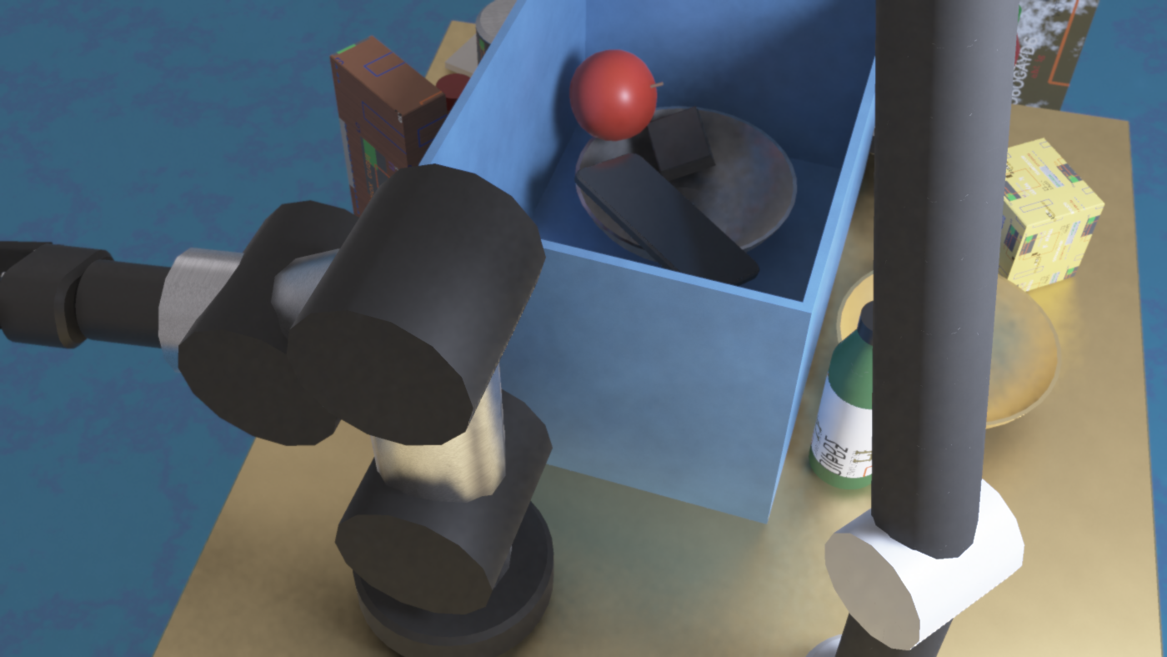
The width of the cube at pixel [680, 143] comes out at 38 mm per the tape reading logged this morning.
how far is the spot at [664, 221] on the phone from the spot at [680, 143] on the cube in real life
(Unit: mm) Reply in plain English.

93 mm

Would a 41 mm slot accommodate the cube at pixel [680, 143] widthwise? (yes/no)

yes

